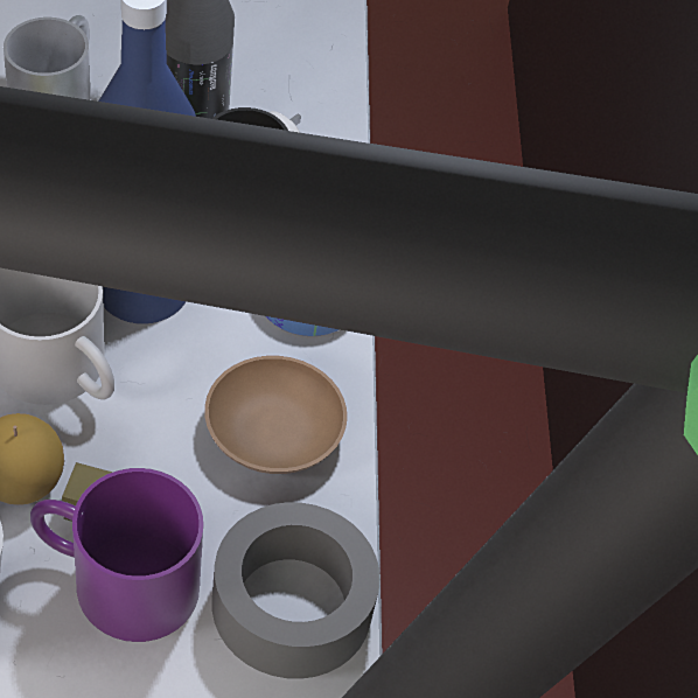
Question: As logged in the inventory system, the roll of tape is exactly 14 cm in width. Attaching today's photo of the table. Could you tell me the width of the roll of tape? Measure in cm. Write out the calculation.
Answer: True size ~ 14.0 cm (from the question)
Answer: 14.0 cm
